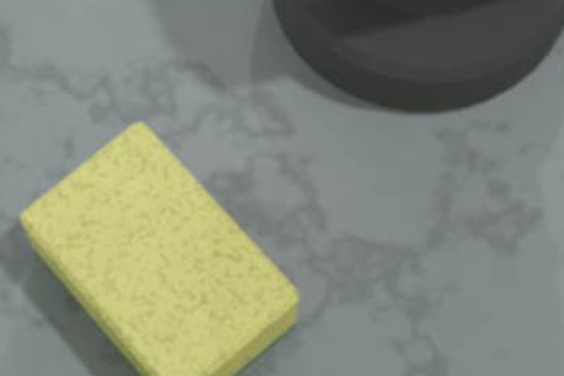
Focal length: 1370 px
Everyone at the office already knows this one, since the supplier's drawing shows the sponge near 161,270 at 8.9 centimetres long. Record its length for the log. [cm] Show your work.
Actual size ≈ 8.9 cm, as given
Answer: 8.9 cm
